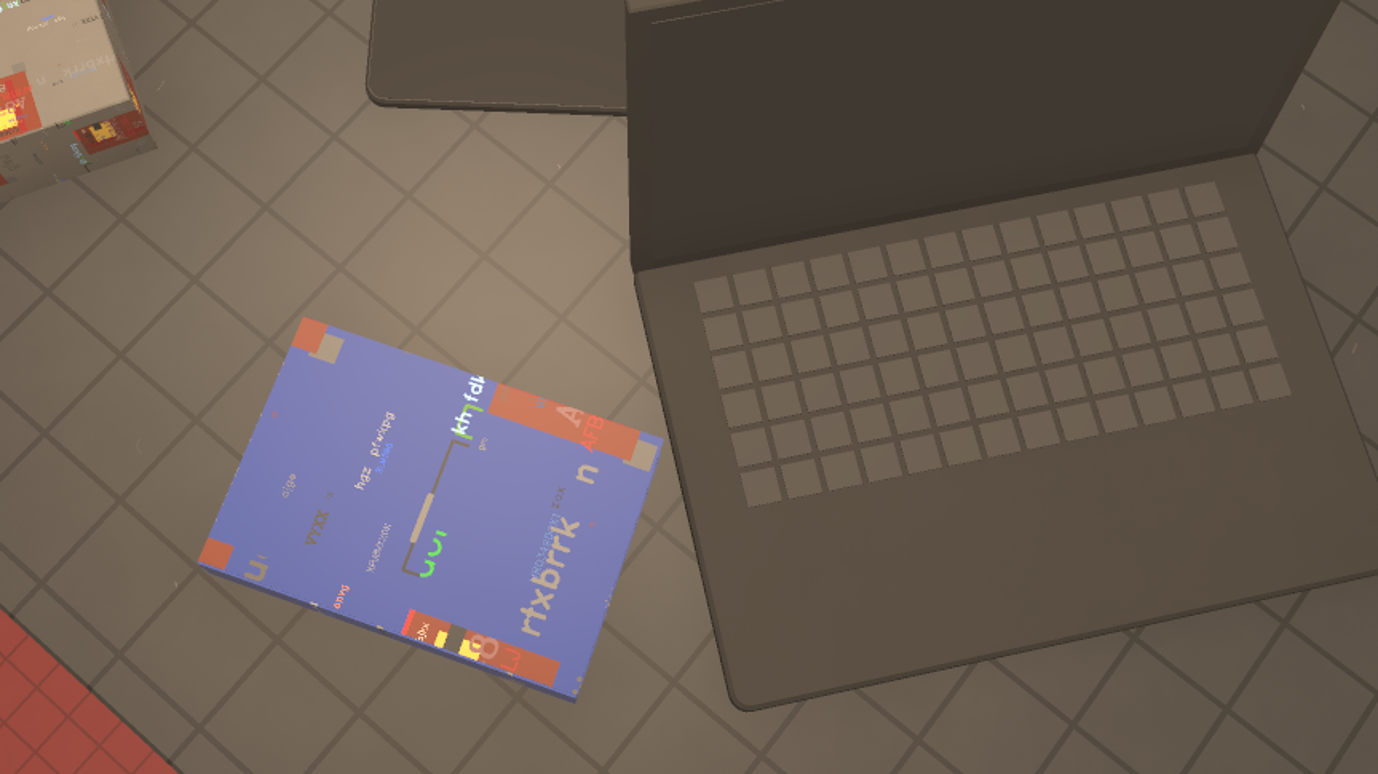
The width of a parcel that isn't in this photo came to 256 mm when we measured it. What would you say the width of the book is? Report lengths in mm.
122 mm

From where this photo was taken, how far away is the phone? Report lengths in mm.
839 mm

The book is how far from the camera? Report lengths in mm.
737 mm

